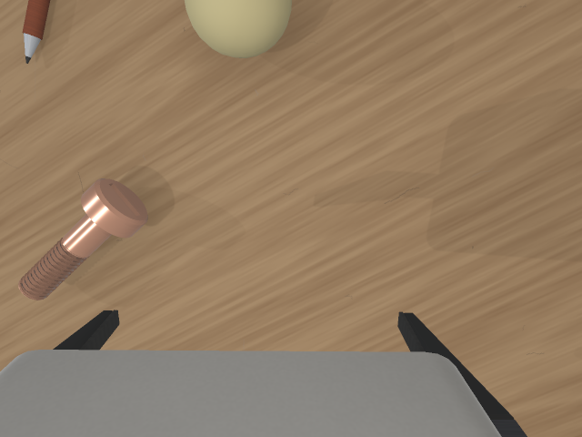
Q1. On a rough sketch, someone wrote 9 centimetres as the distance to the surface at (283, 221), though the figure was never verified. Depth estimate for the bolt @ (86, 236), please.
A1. approx. 23 centimetres

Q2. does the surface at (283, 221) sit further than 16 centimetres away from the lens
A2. yep

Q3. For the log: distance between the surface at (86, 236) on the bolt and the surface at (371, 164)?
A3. approx. 18 centimetres

